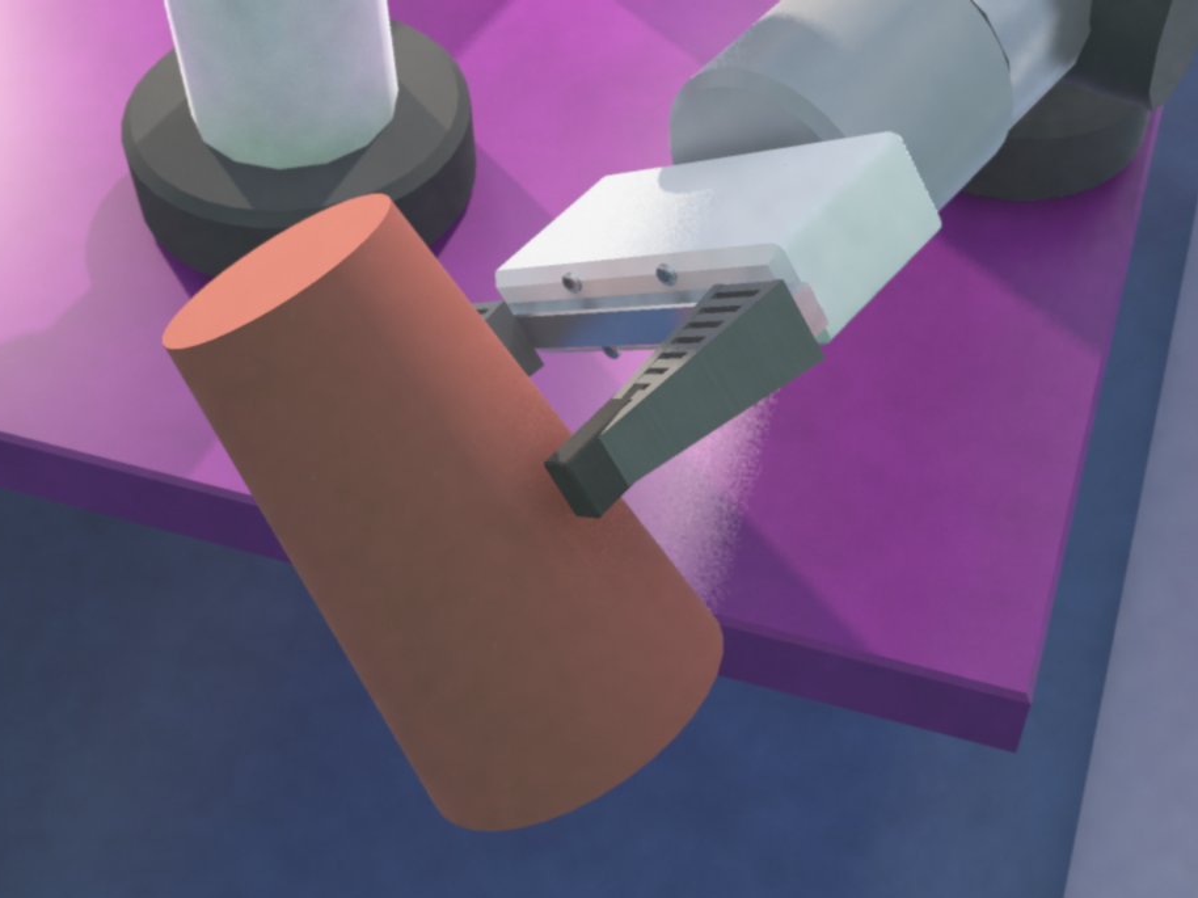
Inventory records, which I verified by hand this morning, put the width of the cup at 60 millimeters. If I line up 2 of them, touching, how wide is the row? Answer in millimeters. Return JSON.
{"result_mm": 120}
